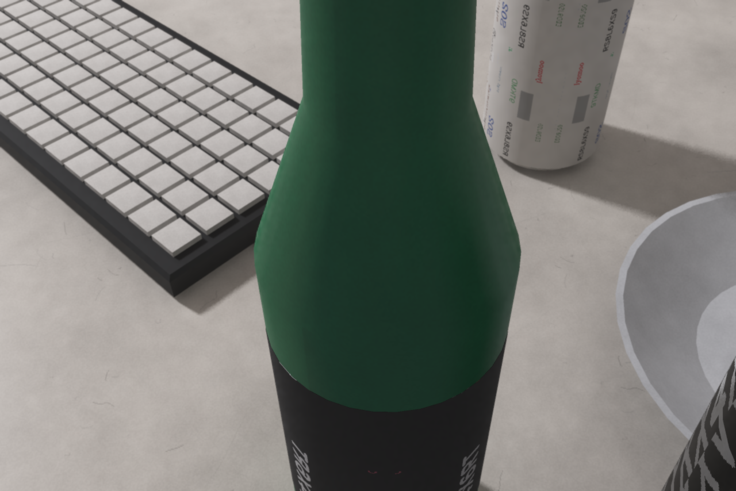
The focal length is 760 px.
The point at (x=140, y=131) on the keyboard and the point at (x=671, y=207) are 27.6 cm apart.
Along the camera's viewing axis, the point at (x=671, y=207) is 38 cm out.
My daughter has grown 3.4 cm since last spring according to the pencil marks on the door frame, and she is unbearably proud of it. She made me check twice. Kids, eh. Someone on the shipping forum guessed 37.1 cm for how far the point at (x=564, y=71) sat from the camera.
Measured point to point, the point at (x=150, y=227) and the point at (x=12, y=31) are 21.6 cm apart.
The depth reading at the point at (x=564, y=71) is 35.2 cm.
